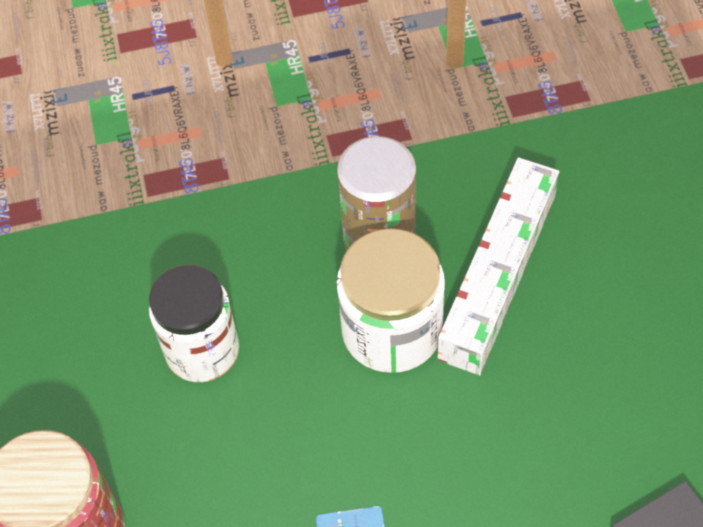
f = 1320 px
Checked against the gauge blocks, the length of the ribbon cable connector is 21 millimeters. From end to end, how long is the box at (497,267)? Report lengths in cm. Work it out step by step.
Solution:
Distance from the camera ≈ 116.7 cm
Edge pixels: (455, 366), (539, 165)
Span in the image = √((539 − 455)² + (366 − 165)²) = 218 px
Real span = distance from the camera × span in the image ÷ focal length = 116.7 × 218 ÷ 1320 = 19.3 cm
